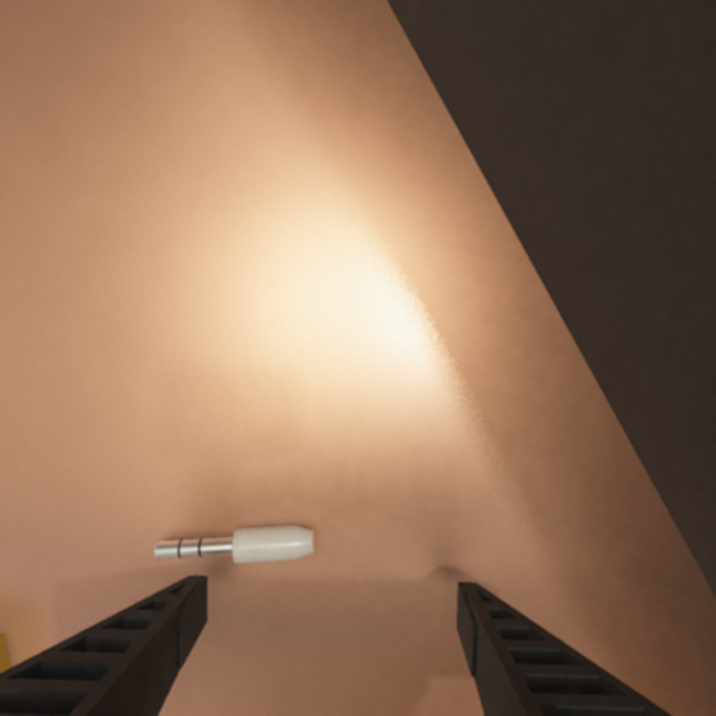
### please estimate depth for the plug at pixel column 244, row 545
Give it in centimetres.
Around 17.8 cm

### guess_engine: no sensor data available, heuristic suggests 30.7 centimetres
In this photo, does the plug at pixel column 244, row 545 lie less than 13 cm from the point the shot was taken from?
No

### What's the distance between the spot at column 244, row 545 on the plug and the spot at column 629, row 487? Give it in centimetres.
Around 14.8 cm

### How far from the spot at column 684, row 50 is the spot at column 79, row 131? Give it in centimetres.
Around 19.4 cm

